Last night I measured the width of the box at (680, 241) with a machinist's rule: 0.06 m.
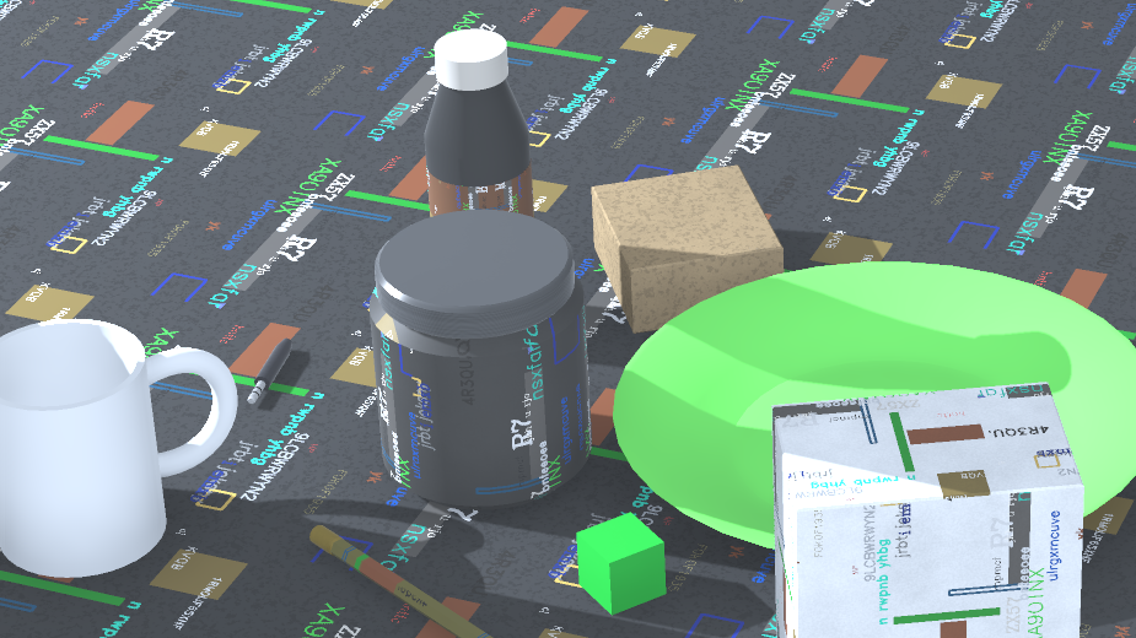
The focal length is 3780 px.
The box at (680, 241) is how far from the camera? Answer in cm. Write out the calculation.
Actual span = 6.0 cm (given)
Opposite edges: (605, 267), (755, 199)
Apparent span = √((755 − 605)² + (267 − 199)²) = 165 px
Distance = focal length × actual span ÷ apparent span = 3780 × 6.0 ÷ 165 = 137.5 cm
